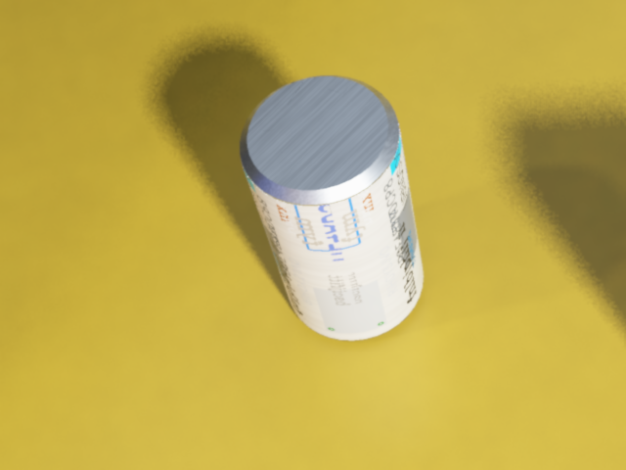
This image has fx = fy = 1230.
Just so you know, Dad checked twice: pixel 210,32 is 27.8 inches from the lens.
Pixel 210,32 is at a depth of 27.8 inches.
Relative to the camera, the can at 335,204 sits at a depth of 19.1 inches.
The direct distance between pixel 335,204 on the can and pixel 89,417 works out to 7.1 inches.
